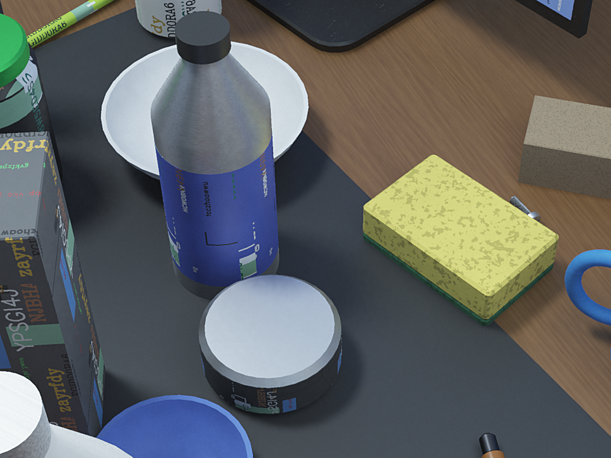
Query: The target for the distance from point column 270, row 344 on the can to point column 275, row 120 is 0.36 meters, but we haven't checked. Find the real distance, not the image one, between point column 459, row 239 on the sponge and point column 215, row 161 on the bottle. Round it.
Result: Just about 0.17 meters.
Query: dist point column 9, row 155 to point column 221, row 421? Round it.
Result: approx 0.2 meters
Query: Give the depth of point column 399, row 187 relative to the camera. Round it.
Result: I'd say 0.81 meters.
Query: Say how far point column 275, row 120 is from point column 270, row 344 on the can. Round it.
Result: roughly 0.22 meters
